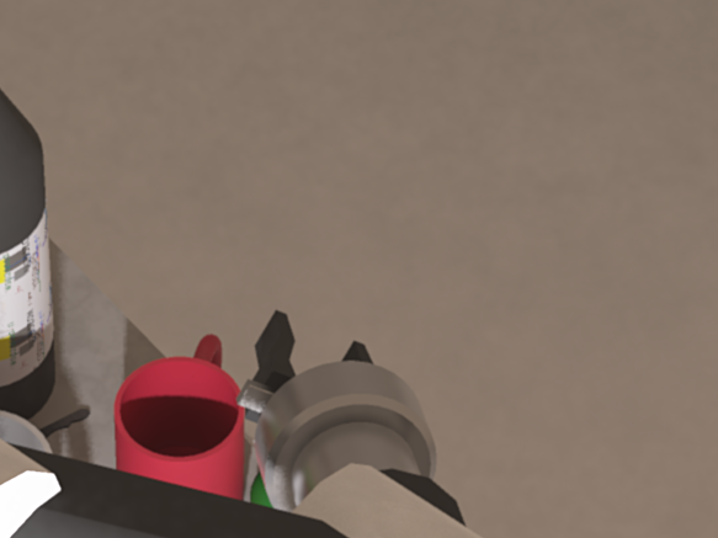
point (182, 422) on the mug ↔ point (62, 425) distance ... 7 centimeters
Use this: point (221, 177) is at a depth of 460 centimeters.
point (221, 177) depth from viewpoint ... 460 centimeters
